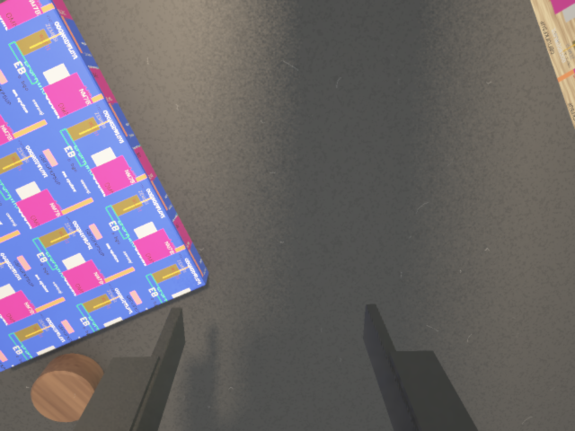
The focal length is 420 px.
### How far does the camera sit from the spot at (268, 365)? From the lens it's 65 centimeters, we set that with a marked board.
65 centimeters

